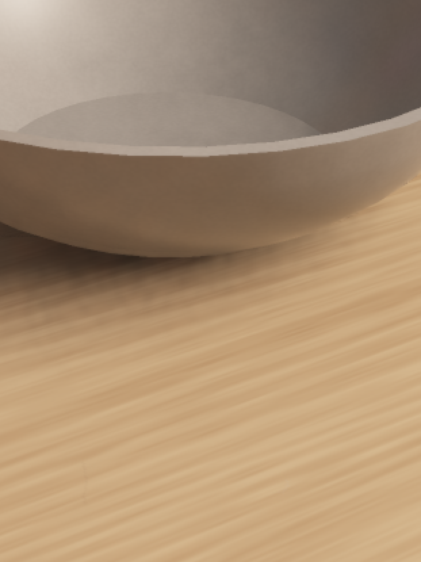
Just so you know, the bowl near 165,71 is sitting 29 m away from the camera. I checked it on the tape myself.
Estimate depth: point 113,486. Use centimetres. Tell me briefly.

Around 19.1cm.

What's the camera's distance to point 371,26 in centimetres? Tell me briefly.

Looks like 28.2cm.

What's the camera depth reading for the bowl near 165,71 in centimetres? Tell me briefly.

That 29 m doesn't fit this picture. I'd estimate 29.4cm.

